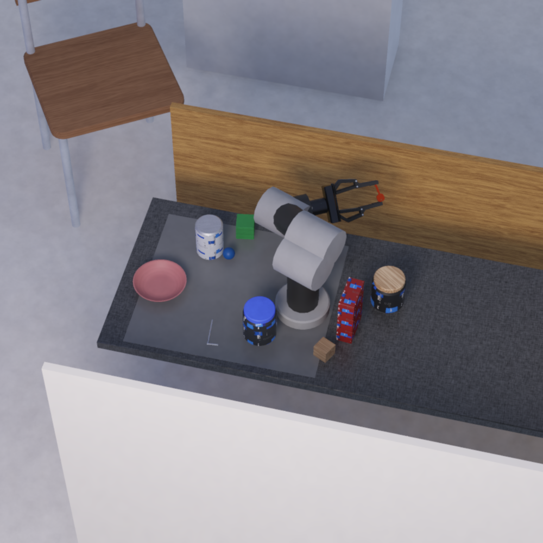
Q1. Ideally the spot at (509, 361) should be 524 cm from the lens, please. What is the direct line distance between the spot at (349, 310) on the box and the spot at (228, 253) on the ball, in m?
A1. Roughly 0.43 m

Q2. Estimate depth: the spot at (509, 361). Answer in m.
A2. Roughly 3.79 m

